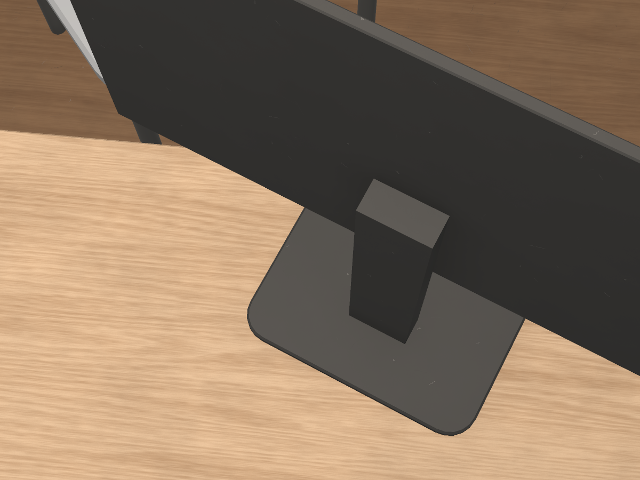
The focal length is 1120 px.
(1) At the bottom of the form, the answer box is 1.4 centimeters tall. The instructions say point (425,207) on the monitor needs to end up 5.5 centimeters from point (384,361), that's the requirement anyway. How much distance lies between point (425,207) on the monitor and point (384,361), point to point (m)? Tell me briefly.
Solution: They're about 0.274 meters apart.
